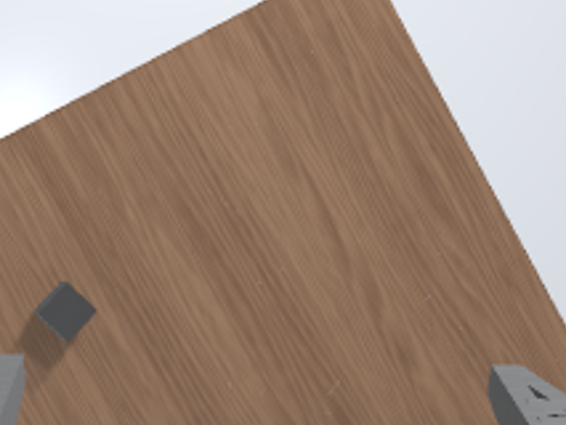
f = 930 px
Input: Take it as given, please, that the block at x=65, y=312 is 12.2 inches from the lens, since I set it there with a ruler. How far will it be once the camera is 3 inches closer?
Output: 9.2 inches
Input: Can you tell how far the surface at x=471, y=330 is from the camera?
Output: 15.2 inches
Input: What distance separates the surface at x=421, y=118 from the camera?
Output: 15.1 inches
